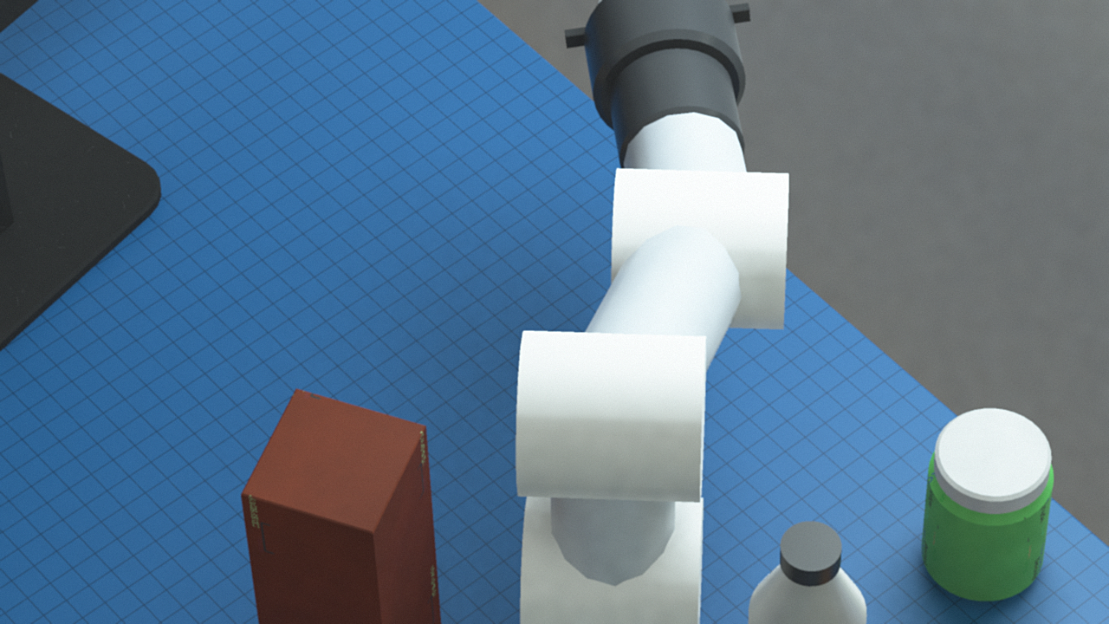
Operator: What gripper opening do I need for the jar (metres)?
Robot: 0.06 metres
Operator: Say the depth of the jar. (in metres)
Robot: 2.06 metres
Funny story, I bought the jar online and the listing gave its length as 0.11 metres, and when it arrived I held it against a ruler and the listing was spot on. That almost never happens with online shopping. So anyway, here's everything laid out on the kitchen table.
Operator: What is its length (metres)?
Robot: 0.11 metres
